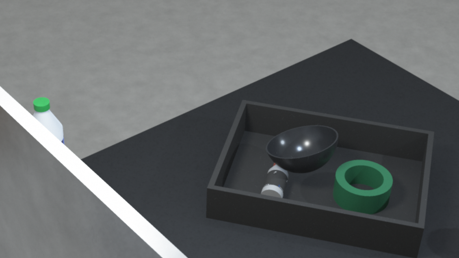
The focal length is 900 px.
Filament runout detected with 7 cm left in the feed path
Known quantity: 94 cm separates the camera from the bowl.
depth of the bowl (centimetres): 94
